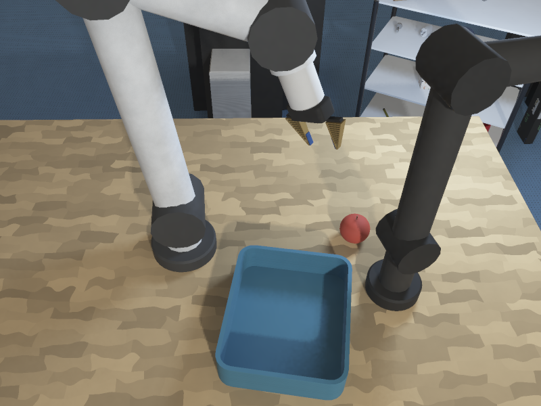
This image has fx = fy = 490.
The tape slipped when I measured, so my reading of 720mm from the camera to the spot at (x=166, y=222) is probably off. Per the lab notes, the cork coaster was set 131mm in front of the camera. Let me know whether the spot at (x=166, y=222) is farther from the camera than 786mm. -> Yes.
